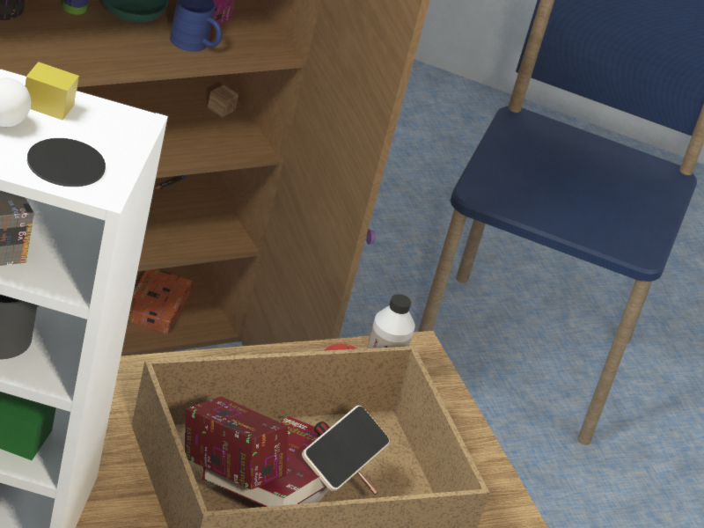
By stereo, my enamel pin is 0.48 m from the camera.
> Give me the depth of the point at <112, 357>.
2.78 m
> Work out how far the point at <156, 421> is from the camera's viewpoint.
2.98 m
